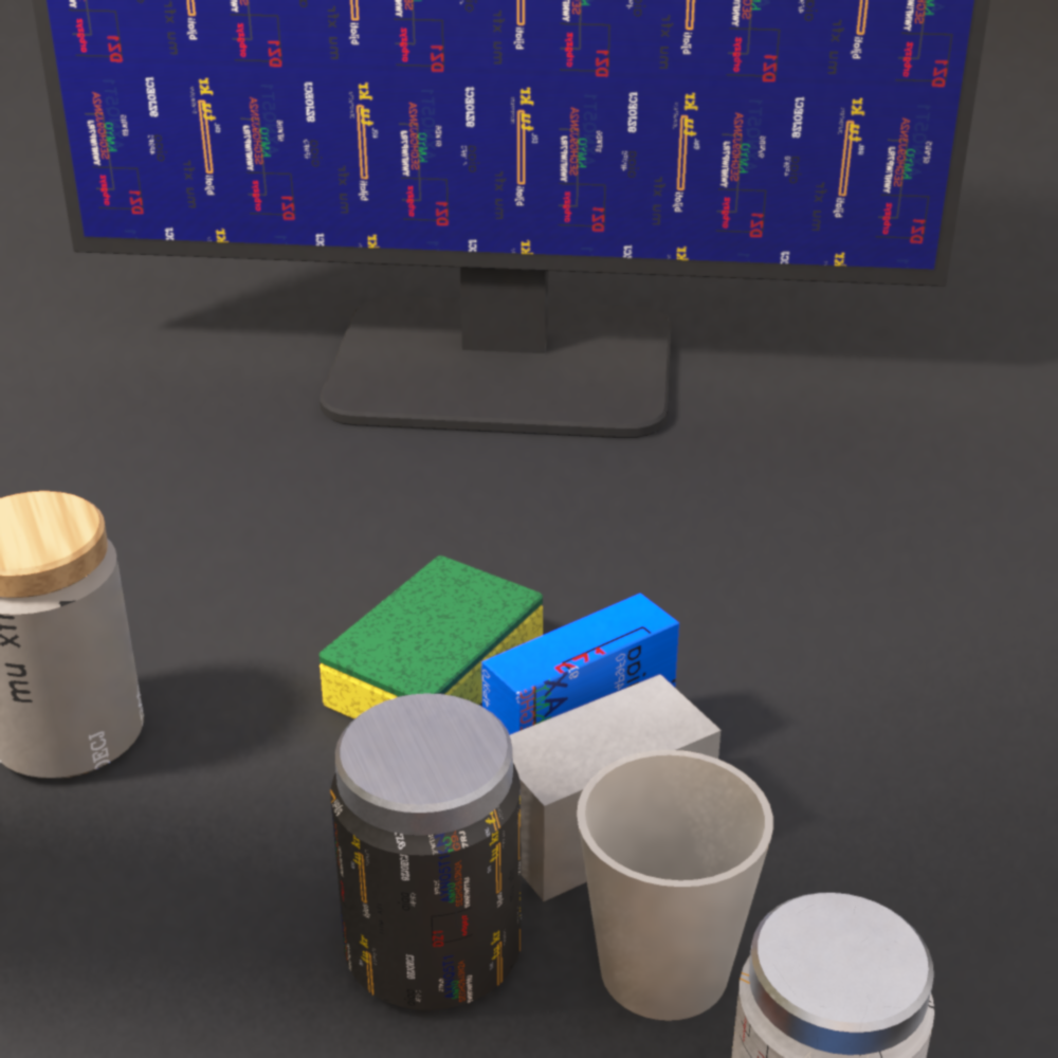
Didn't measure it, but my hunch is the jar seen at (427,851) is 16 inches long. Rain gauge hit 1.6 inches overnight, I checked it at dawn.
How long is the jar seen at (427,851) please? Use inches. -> 5
